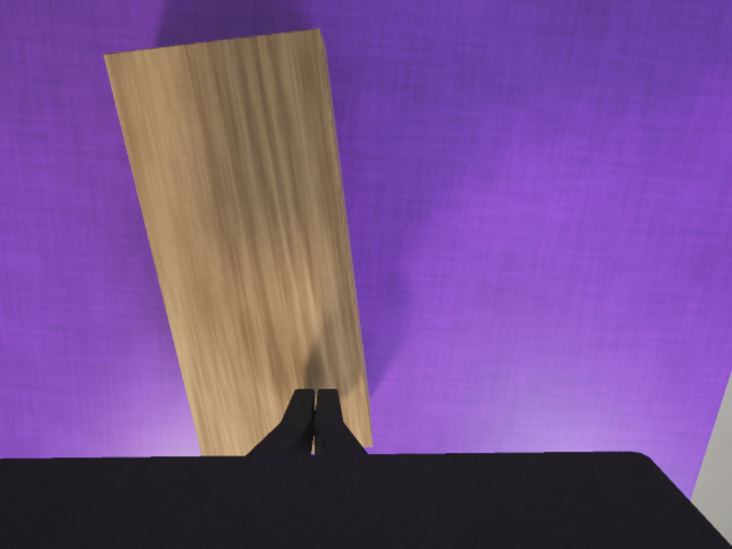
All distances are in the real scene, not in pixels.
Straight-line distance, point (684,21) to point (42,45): 20cm.
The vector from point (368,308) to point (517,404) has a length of 7.1cm.
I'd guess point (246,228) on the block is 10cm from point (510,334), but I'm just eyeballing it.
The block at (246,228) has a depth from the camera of 13.6cm.
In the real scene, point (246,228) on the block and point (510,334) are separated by 10.4cm, point to point.
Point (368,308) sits 17.5cm from the camera.
